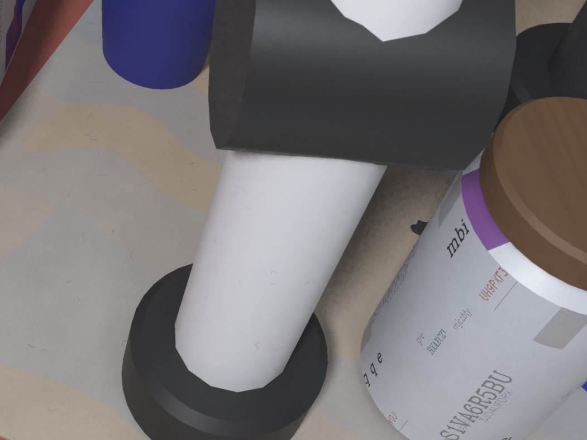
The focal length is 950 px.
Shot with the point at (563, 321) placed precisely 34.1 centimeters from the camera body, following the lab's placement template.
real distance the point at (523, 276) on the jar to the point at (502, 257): 1 centimeter
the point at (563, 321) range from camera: 34.1 centimeters
